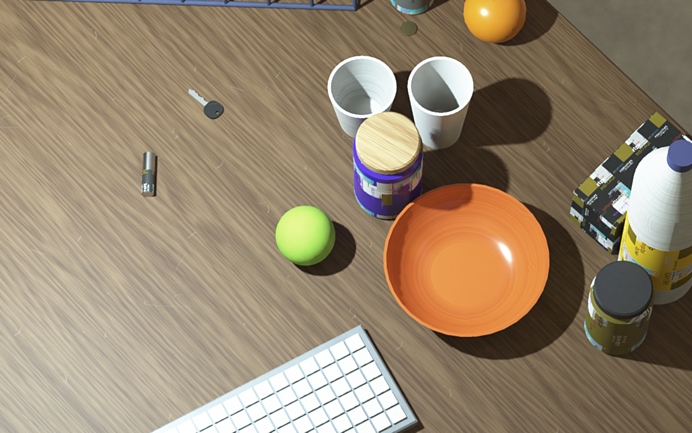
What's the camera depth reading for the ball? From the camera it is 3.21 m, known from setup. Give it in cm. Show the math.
Distance from the camera: about 321.0 cm (from the question)
So the depth is 321.0 cm.
